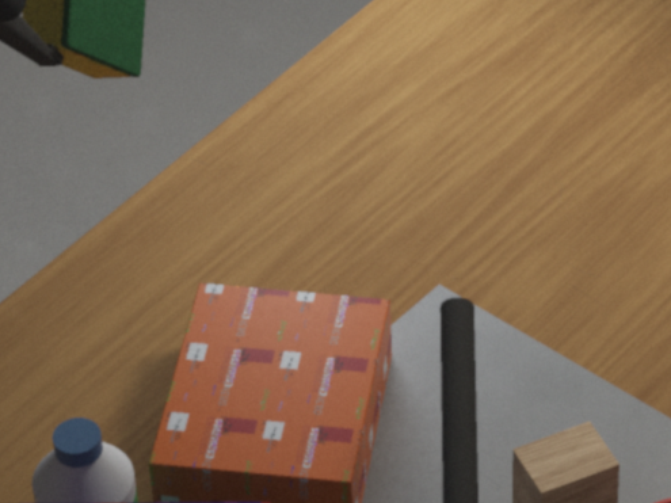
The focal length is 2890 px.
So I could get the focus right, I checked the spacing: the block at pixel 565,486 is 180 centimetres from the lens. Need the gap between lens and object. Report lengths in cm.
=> 180 centimetres
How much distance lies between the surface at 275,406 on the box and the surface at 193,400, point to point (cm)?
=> 5 centimetres
